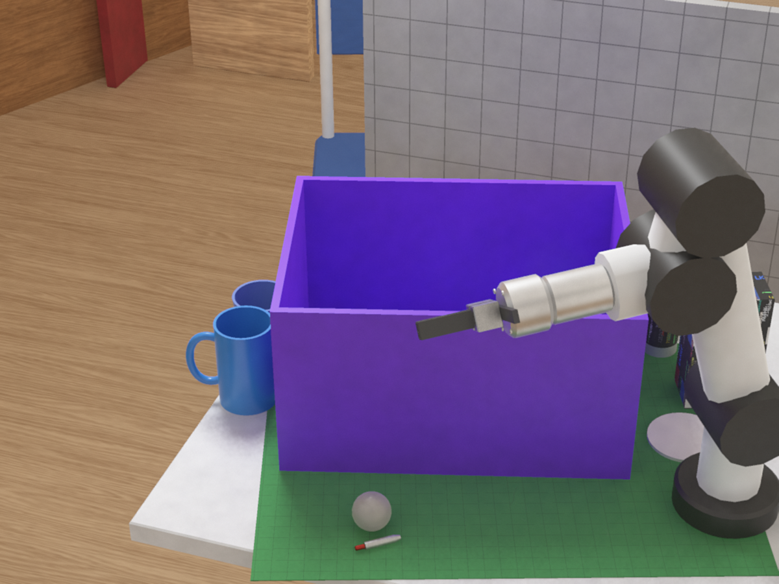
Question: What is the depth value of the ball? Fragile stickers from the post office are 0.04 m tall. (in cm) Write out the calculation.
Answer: Actual span ≈ 4.2 cm
Opposite edges: (357, 525), (385, 497)
Span in the image = √((385 - 357)² + (525 - 497)²) = 40 px
Focal length ≈ 1430 px
Depth = focal length · actual span / span in the image = 1430 · 4.2 / 40 = 150.2 cm
